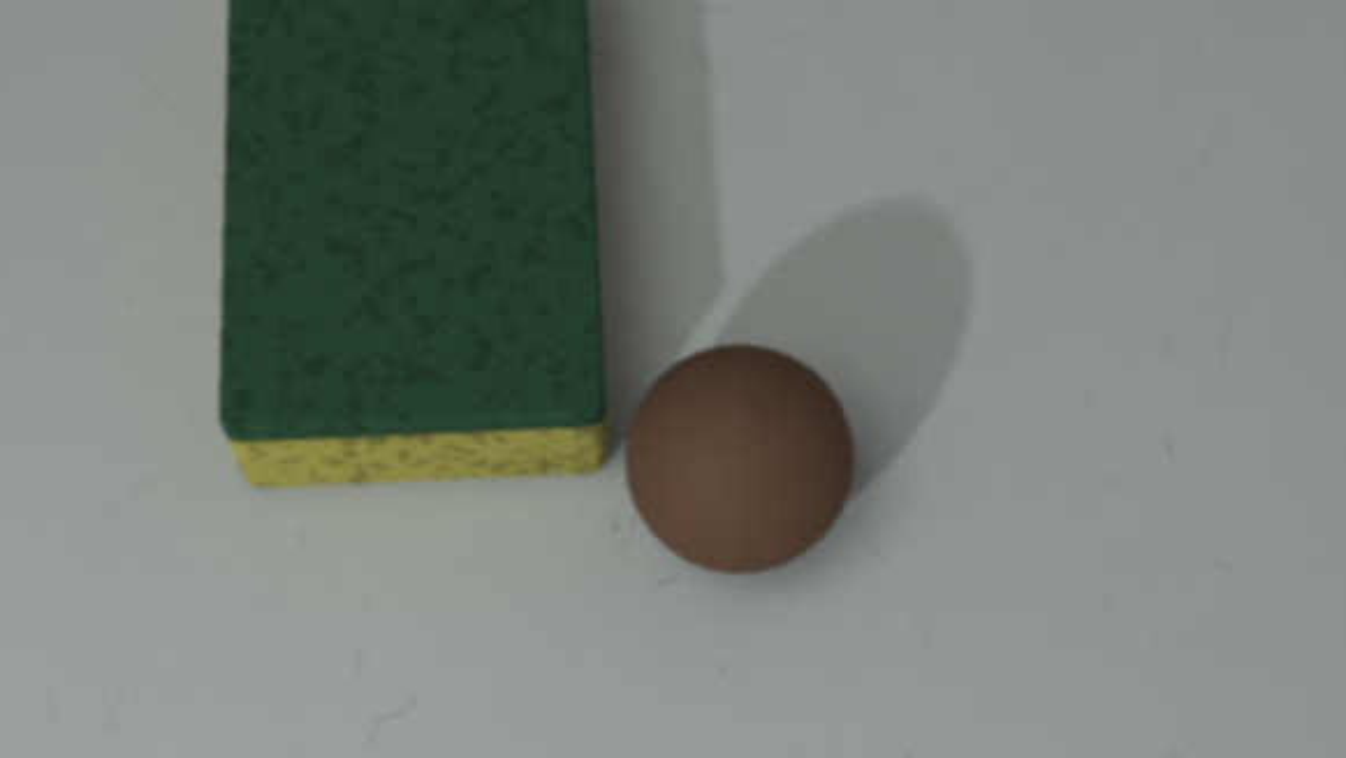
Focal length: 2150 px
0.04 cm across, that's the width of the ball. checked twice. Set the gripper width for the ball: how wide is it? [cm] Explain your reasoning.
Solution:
0.04 cm can't be right, so I'll go by the picture.
Depth ≈ 36.3 cm
Opposite edges: (626, 458), (853, 458)
Apparent size = 853 - 626 = 227 px
Actual size = depth × apparent size / focal length = 36.3 × 227 / 2150 = 3.8 cm
